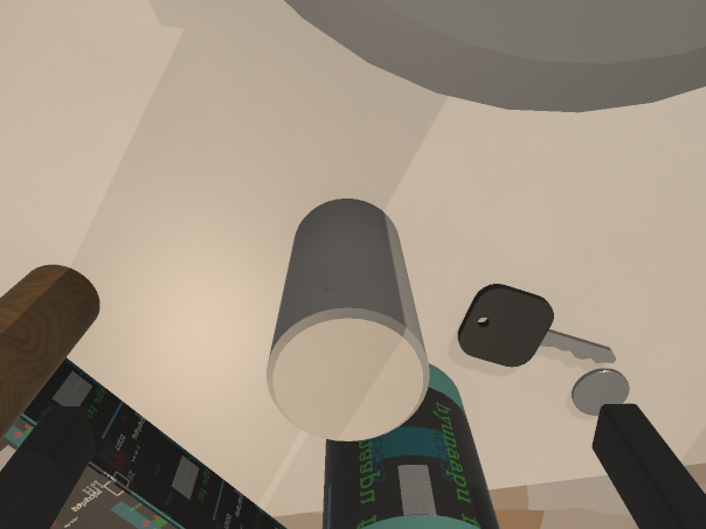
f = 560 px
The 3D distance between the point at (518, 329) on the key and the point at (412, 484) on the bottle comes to 69 mm.
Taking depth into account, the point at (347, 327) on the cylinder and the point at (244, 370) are 99 mm apart.
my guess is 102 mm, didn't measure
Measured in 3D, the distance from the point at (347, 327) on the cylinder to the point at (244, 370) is 99 mm.
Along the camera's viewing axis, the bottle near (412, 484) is 144 mm out.
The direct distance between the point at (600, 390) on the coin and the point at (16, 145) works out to 206 mm.
